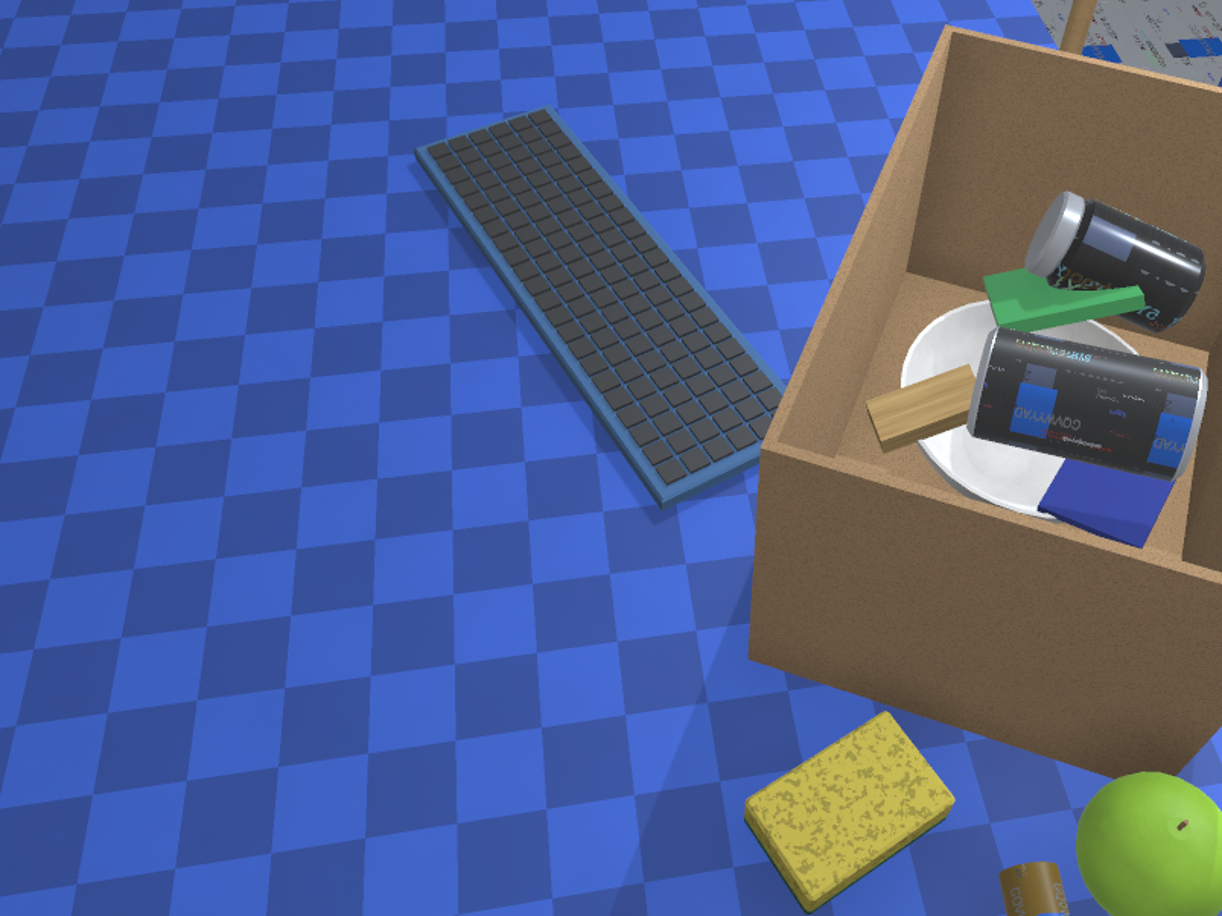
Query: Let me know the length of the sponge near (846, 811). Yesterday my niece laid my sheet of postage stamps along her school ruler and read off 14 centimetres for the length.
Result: 10.3 centimetres
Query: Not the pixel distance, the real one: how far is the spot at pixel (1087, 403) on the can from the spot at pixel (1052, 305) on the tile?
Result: 14.5 centimetres
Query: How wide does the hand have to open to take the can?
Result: 6.4 centimetres
